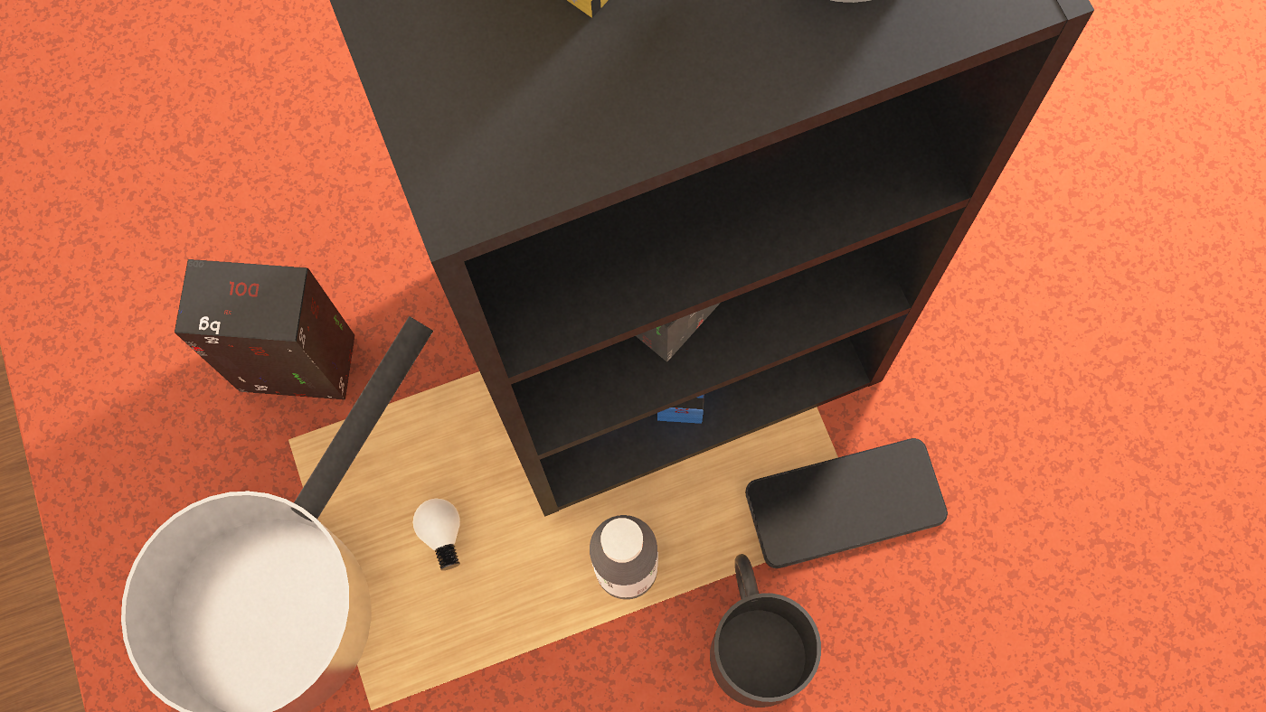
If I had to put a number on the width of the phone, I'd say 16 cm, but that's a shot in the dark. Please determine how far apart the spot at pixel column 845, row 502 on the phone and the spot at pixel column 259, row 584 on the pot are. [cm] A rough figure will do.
48 cm
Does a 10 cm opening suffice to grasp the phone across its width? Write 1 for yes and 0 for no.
1
